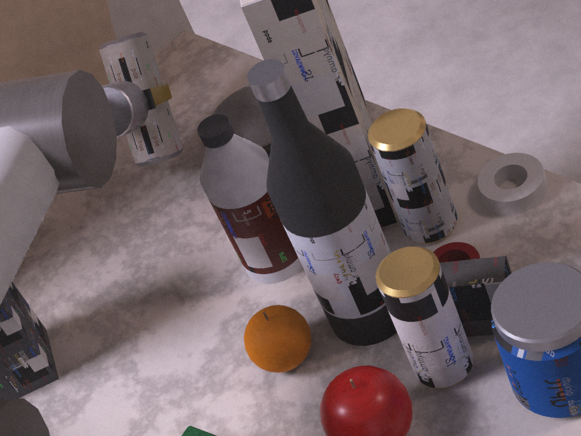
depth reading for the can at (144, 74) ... 55.8 inches
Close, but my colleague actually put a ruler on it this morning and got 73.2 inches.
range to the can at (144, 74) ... 73.2 inches
